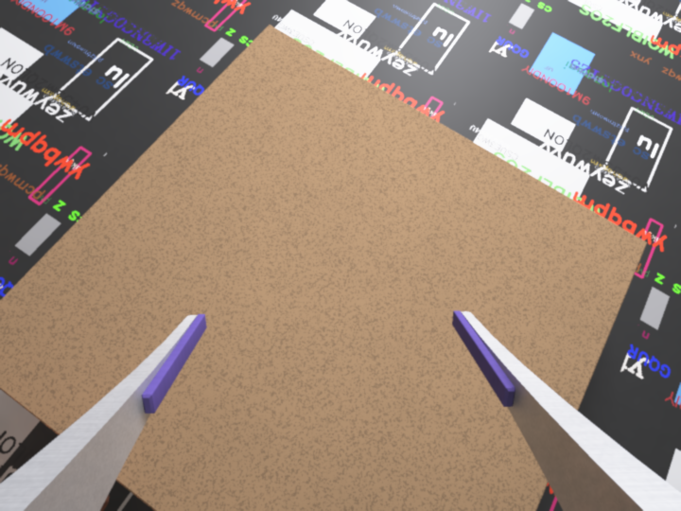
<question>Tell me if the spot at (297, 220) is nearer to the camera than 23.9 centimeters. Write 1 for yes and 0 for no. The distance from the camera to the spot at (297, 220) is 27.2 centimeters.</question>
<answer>0</answer>
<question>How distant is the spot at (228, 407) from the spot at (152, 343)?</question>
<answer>I get 6 centimeters.</answer>
